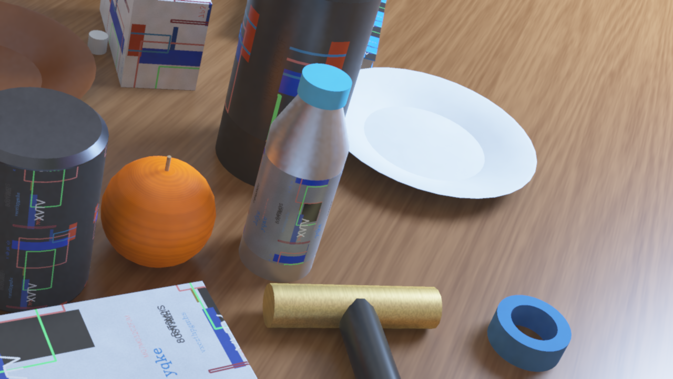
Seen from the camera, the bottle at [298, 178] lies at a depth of 580 millimeters.
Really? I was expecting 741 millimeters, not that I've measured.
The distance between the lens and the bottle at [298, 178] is 580 millimeters.
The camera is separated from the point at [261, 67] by 654 millimeters.
